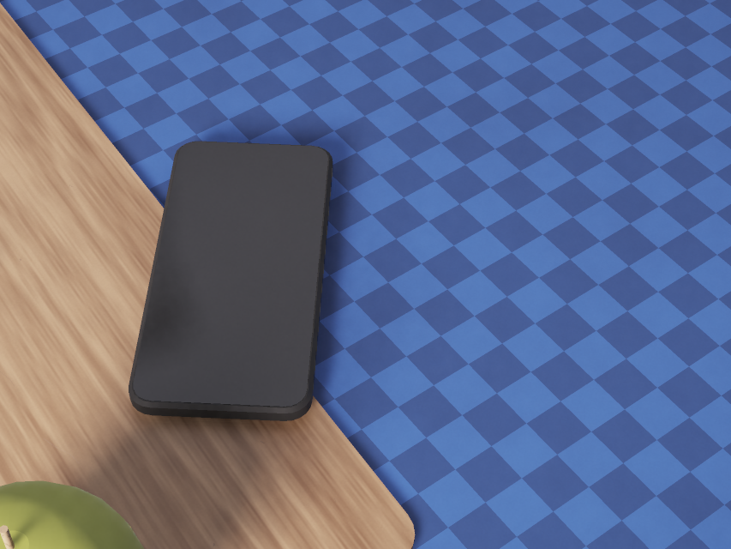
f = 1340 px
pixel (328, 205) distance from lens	57.6 centimetres
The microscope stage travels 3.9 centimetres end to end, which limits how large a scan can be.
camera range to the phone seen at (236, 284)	54.4 centimetres
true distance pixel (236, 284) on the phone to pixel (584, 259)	14.8 centimetres
